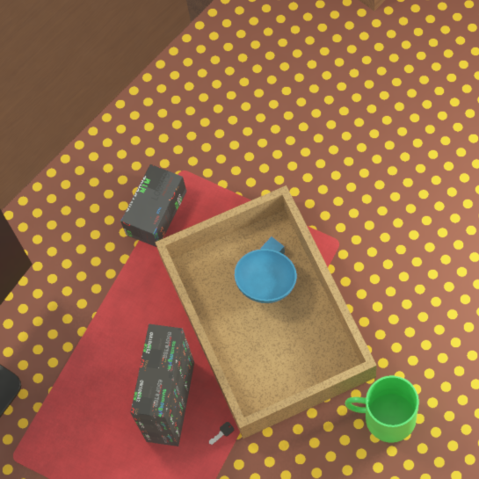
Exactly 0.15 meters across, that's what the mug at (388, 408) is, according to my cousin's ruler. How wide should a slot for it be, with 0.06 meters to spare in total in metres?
0.21 meters
